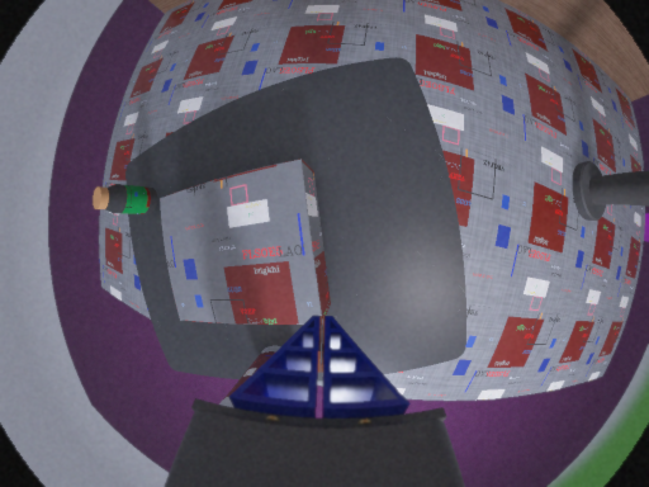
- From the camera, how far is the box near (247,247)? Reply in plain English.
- It's about 20.8 centimeters away.
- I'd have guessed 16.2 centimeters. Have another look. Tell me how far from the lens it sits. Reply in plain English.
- It's 20.8 centimeters away.
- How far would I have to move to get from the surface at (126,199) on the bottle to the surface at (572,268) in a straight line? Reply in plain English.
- 64.5 centimeters or so.
